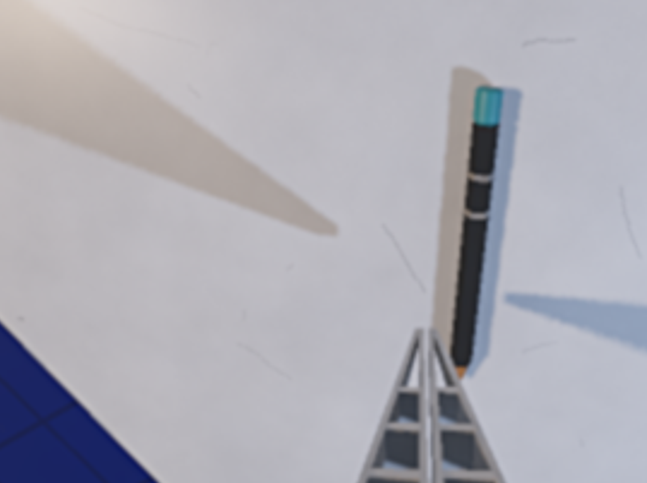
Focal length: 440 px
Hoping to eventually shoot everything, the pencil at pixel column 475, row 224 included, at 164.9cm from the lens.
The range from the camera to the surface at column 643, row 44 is 10.6cm.
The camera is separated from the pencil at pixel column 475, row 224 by 13.8cm.
